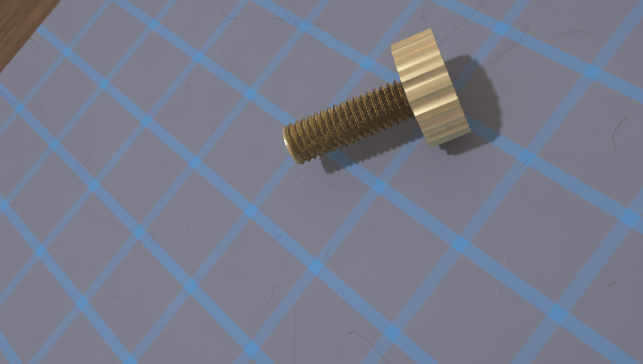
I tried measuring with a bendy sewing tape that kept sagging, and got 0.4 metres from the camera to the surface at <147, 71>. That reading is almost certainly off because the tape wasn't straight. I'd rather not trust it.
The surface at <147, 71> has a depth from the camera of 0.29 metres.
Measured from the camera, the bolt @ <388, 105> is 0.21 metres away.
